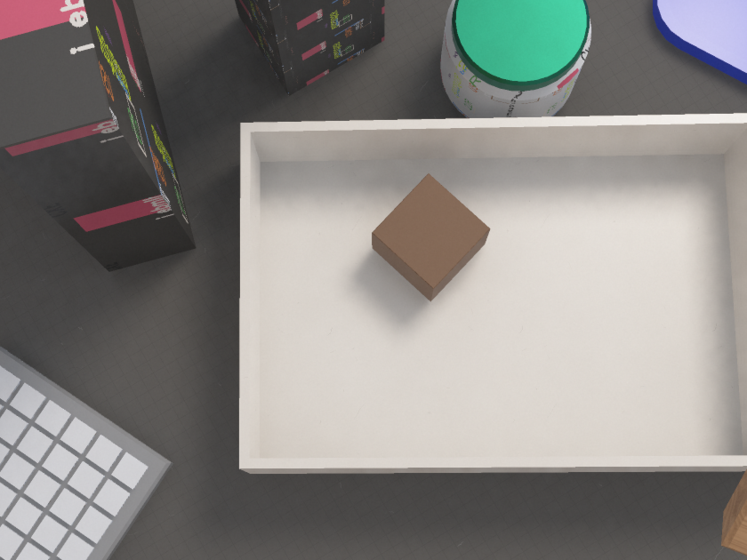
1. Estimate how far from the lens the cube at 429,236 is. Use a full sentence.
The cube at 429,236 has a depth from the camera of 34.4 inches.
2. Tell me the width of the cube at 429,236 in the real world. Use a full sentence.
The cube at 429,236 measures 2.1 inches across.
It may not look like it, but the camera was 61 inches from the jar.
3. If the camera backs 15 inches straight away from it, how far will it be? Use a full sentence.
It works out to 76 inches.
